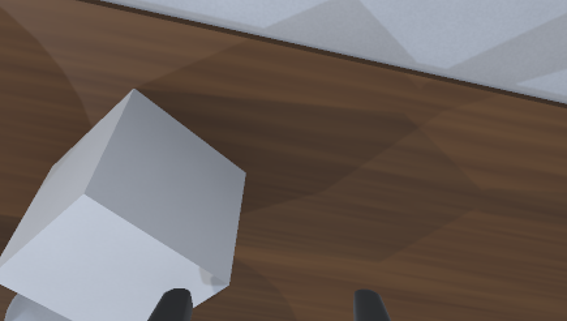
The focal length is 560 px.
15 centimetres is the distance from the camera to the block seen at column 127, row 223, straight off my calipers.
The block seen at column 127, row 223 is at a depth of 15 centimetres.
